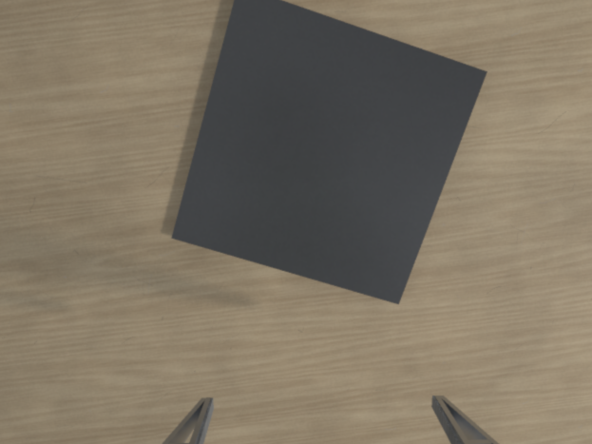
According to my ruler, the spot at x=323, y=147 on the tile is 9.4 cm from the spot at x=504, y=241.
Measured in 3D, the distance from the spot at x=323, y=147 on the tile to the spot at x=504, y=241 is 9.4 cm.
